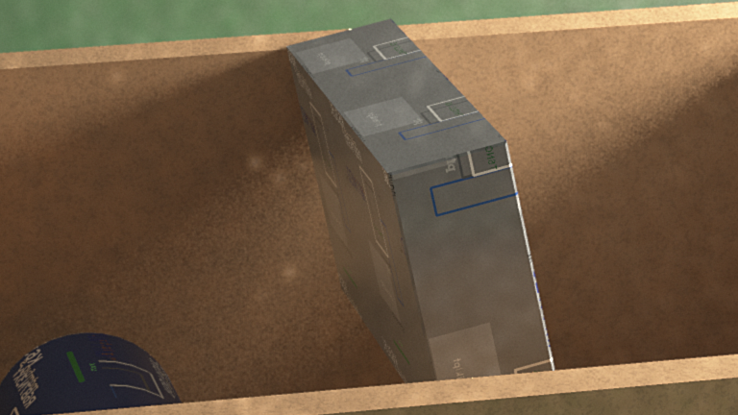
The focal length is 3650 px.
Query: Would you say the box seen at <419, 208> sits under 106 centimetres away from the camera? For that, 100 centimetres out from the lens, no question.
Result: Yes.
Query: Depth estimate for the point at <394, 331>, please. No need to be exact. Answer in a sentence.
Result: That's 107 centimetres.
